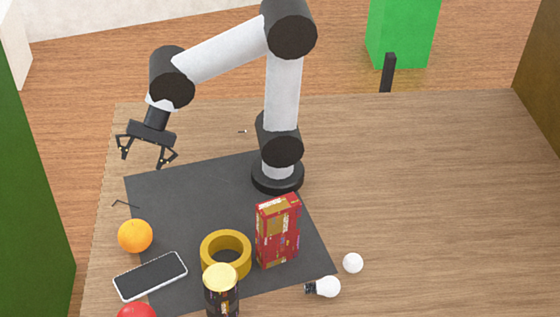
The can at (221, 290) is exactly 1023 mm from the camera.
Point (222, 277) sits 1041 mm from the camera.
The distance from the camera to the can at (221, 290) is 1023 mm.
